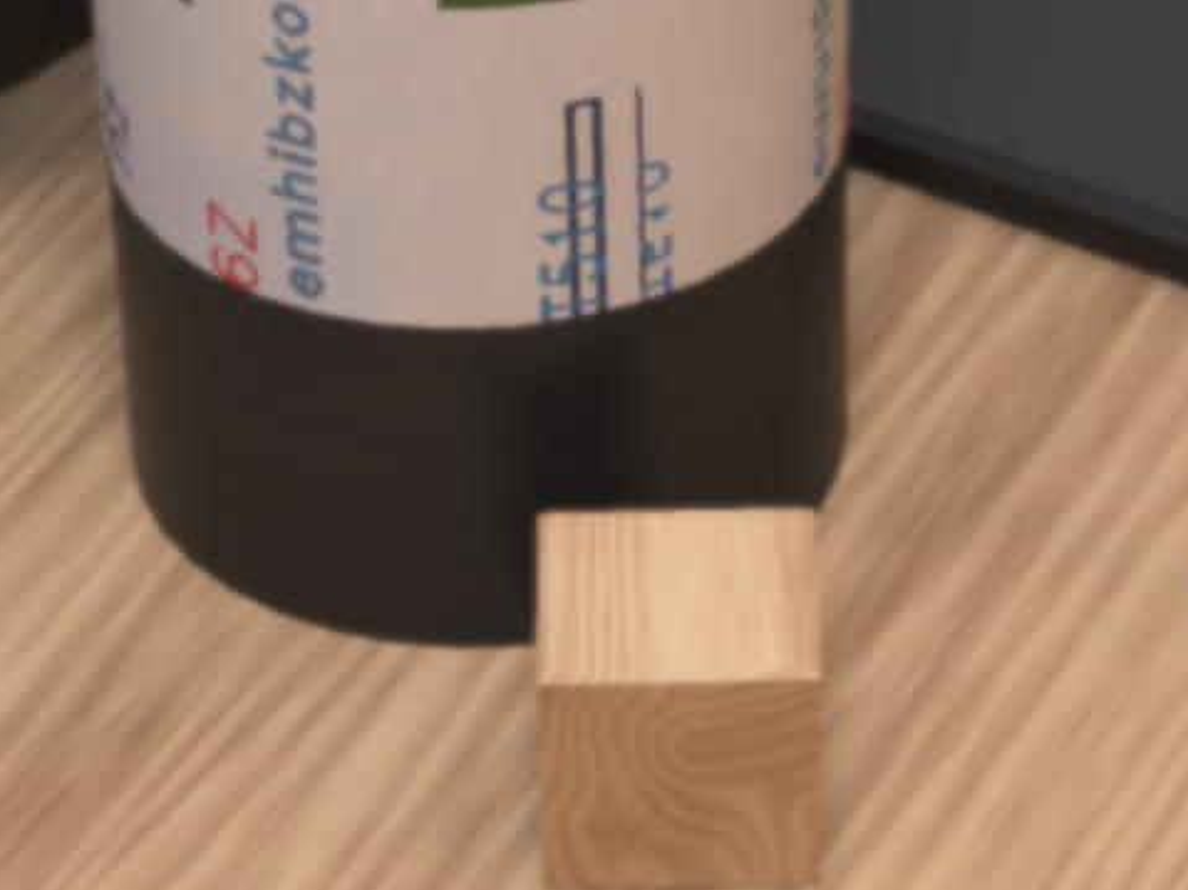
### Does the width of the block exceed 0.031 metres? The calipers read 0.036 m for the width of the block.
Yes

